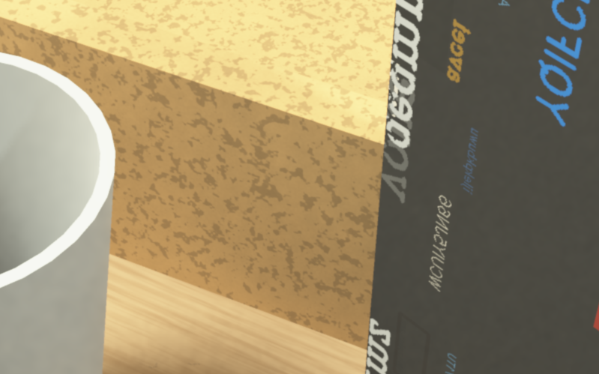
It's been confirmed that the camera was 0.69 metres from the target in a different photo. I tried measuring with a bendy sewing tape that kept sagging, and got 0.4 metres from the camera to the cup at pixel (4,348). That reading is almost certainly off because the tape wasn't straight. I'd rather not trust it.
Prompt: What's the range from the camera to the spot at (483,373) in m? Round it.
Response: 0.31 metres.

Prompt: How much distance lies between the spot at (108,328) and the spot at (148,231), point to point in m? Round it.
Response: 0.03 metres.

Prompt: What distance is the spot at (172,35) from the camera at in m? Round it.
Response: 0.38 metres.

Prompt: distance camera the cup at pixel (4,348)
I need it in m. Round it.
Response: 0.29 metres.

